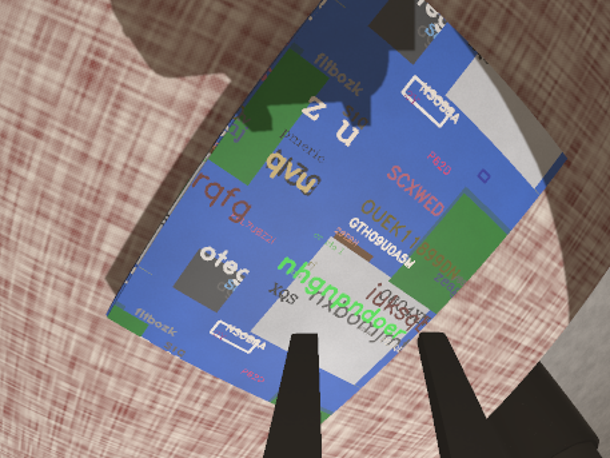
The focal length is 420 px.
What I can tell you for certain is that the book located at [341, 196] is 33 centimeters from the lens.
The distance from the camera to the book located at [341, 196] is 33 centimeters.
